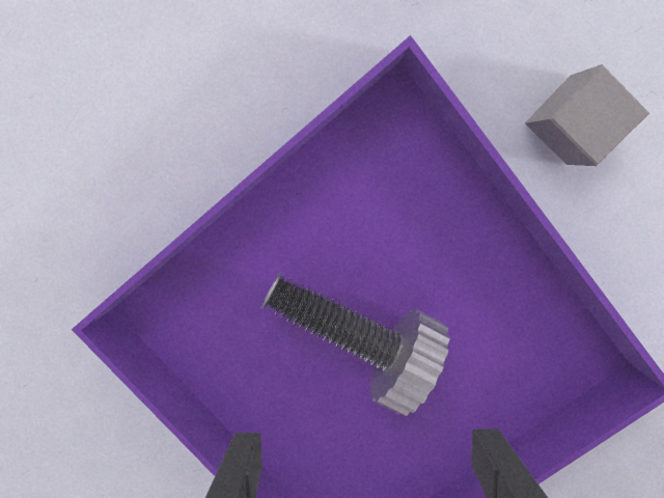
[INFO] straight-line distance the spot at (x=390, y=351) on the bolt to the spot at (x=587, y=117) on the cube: 13.2 cm.
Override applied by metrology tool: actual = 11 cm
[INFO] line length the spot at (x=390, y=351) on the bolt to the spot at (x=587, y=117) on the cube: 11 cm.
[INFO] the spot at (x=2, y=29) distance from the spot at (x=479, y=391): 25.1 cm.
